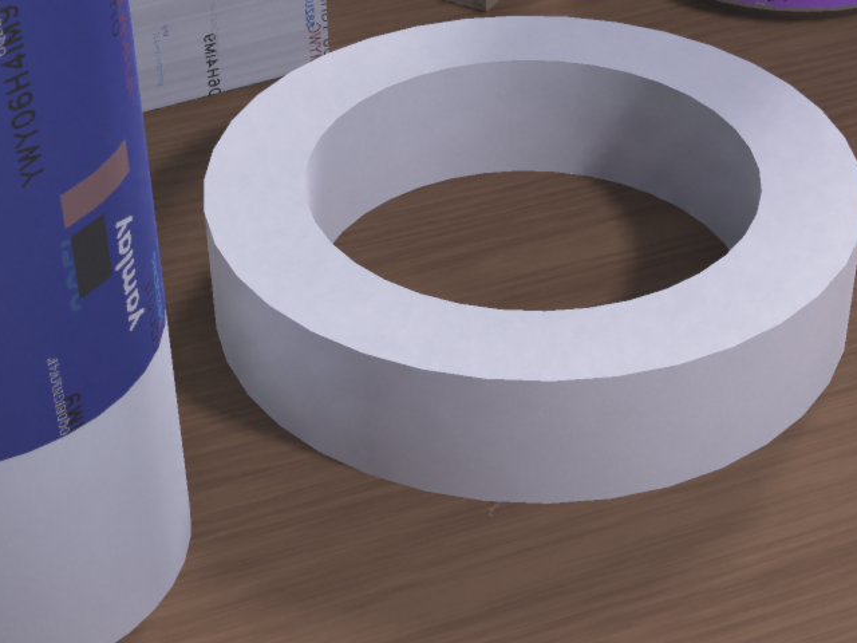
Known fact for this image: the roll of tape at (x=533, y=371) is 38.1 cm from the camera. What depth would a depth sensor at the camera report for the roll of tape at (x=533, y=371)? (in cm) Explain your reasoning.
Depth = 38.1 cm, as given
There's nothing to calculate: the depth is 38.1 cm.
